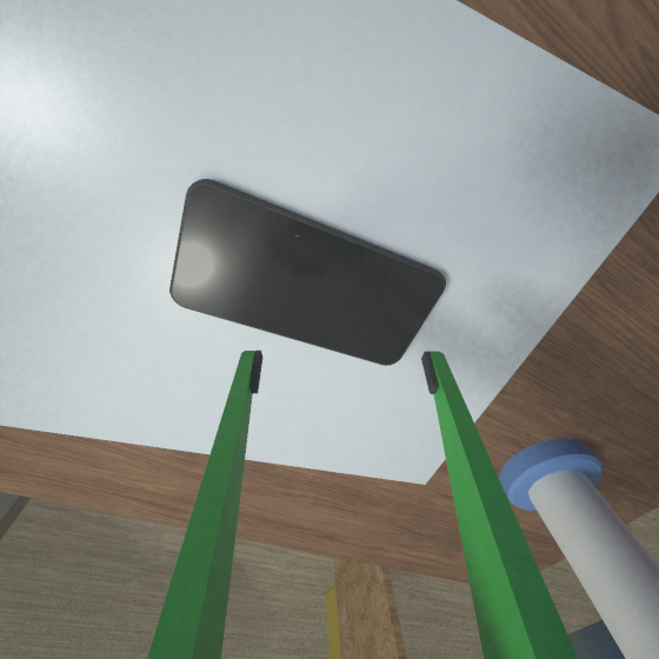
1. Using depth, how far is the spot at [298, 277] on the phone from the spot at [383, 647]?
62.1 in
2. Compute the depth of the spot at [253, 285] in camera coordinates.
7.4 in
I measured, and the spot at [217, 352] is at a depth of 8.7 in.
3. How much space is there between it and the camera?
8.7 in
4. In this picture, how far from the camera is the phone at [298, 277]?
7.4 in
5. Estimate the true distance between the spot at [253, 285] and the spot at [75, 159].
4 in
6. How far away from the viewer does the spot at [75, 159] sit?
6.1 in
